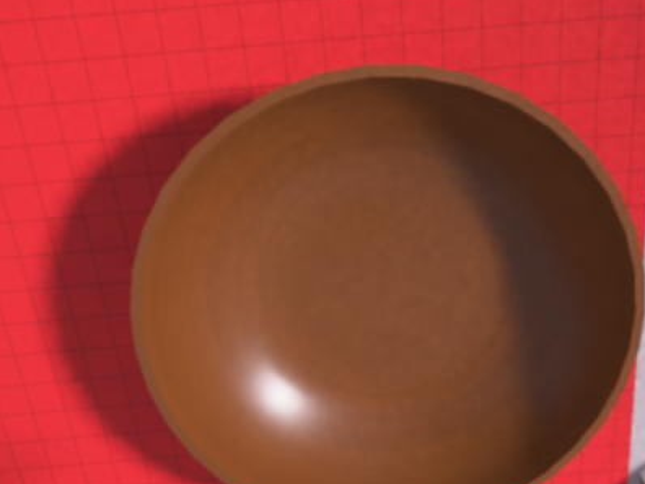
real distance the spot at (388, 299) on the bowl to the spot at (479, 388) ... 45 mm
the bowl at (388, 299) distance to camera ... 234 mm
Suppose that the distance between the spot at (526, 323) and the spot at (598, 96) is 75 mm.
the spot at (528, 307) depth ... 227 mm
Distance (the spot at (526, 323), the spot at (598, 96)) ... 75 mm
